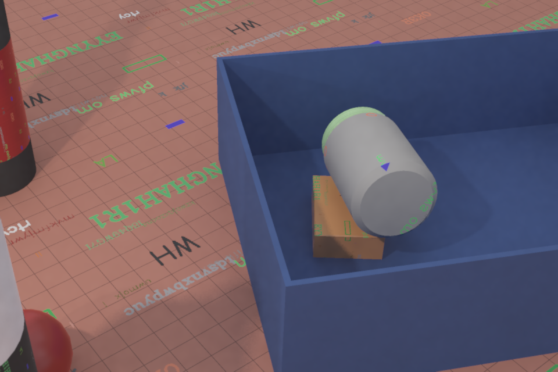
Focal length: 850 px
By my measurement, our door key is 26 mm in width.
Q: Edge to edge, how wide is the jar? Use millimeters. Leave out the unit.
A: 72
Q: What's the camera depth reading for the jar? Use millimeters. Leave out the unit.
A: 677
